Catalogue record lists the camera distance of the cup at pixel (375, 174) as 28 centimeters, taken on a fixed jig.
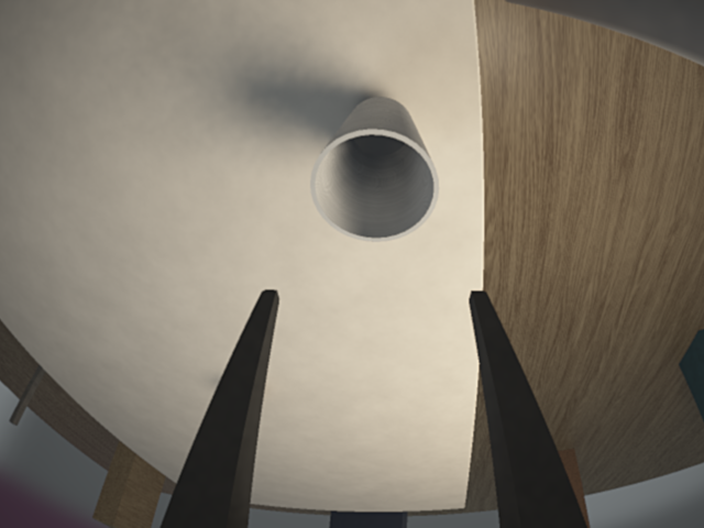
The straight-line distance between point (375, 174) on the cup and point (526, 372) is 192 centimeters.
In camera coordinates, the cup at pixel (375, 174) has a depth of 28 centimeters.
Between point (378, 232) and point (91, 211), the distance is 32 centimeters.
